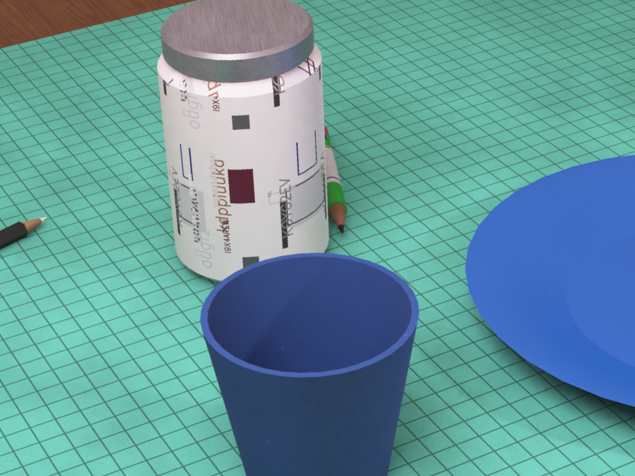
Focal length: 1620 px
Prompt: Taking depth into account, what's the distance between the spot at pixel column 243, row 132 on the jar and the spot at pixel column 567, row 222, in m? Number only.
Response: 0.186

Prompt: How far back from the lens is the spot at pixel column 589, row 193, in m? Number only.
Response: 0.864

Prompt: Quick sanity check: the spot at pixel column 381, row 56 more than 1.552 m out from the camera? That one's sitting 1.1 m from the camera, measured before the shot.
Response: No

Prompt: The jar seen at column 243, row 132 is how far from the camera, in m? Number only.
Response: 0.811

